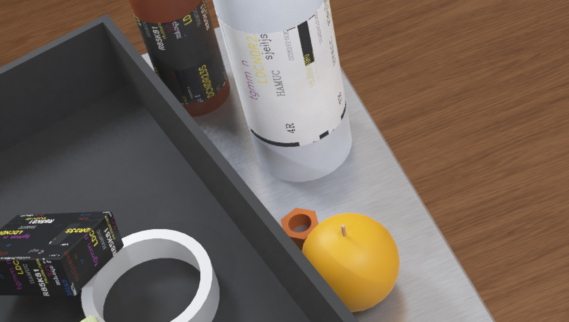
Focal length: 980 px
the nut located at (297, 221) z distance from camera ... 71 cm
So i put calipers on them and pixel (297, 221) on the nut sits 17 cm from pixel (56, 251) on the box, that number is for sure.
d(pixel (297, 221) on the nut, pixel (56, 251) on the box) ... 17 cm
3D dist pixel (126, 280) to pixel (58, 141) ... 16 cm
